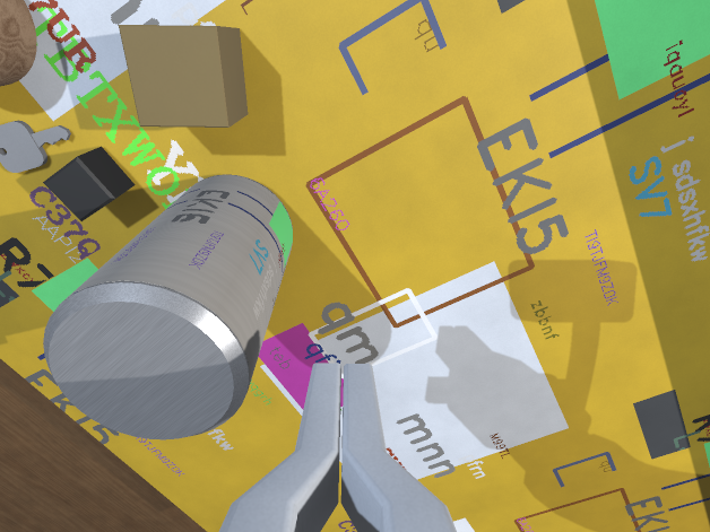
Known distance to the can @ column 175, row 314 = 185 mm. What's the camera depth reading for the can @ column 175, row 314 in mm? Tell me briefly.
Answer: 185 mm, going by the figure you gave.
